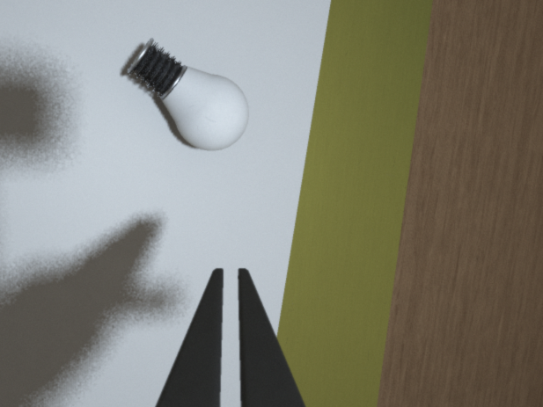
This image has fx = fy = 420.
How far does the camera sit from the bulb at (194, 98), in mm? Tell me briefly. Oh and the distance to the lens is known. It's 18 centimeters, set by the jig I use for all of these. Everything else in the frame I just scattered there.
From what you told me, 180 mm.
